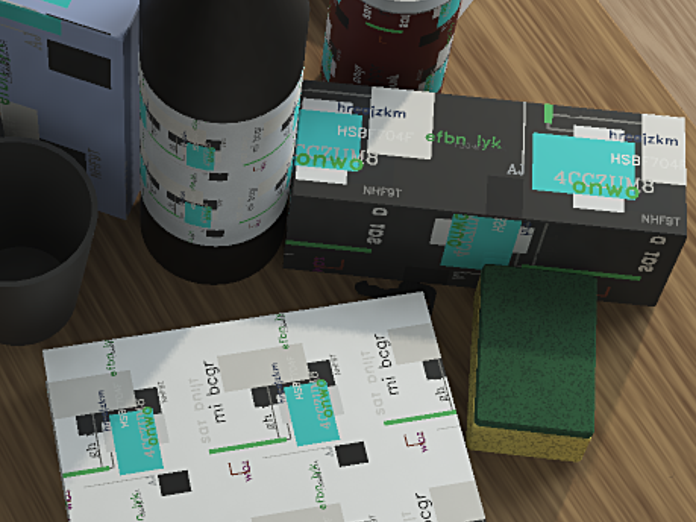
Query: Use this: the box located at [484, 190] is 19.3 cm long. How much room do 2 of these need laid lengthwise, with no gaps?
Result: 38.6 cm
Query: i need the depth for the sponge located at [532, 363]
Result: 97.4 cm
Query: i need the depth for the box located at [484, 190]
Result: 97.9 cm
